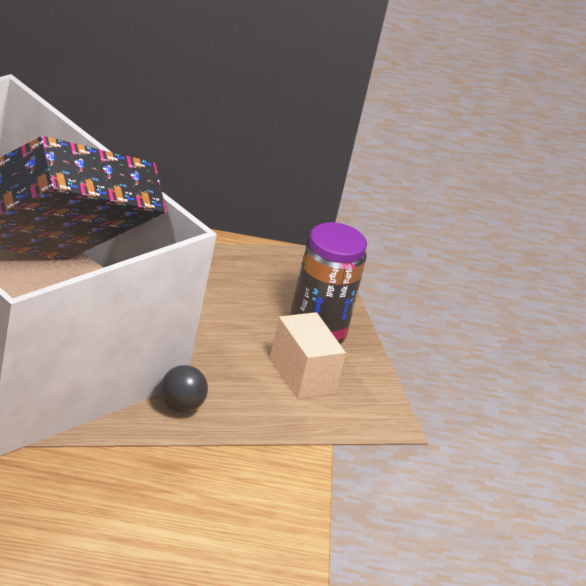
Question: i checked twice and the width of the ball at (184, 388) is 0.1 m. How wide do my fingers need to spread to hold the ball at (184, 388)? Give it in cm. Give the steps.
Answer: Physical size ≈ 10.0 cm (as stated)
No estimate is needed, so the answer is 10.0 cm.
